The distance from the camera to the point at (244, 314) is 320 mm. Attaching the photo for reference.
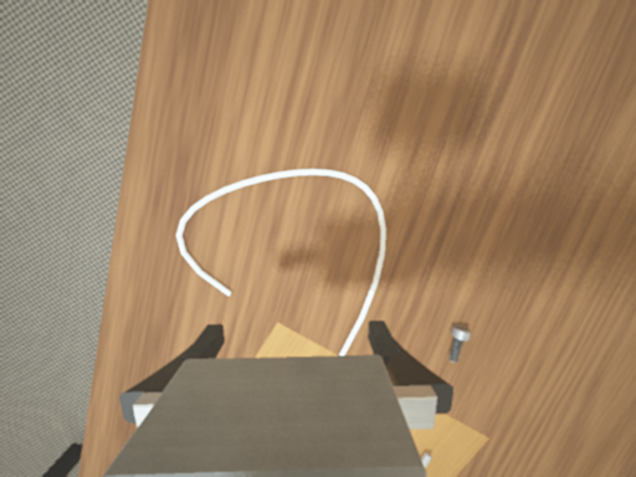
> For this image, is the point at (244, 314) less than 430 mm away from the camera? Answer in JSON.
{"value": true}
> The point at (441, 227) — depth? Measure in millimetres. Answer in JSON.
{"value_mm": 305}
